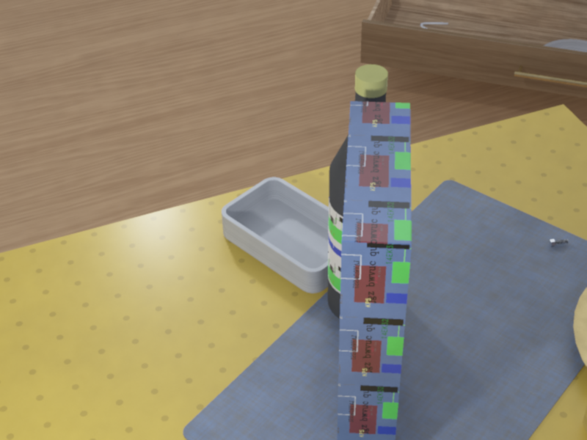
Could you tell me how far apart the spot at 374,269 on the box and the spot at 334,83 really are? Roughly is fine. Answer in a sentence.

It's about 181 cm.

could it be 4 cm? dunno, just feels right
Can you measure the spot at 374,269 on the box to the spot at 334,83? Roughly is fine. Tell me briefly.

Roughly 181 cm.

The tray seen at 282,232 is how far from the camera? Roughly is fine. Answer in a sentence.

The tray seen at 282,232 sits about 125 cm away.

